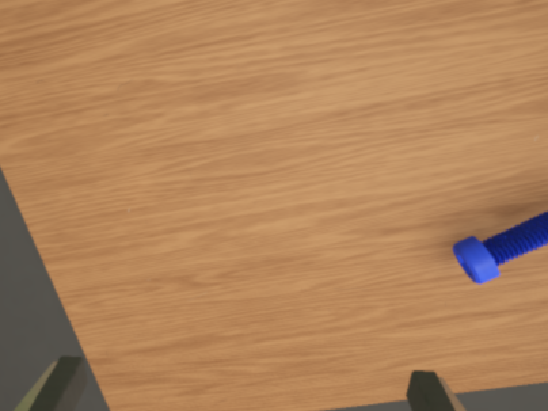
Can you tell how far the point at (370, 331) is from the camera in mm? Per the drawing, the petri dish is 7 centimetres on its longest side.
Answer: 257 mm
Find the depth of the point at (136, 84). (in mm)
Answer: 187 mm
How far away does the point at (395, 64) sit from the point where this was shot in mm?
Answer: 191 mm
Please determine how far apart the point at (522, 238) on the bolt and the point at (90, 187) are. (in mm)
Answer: 237 mm
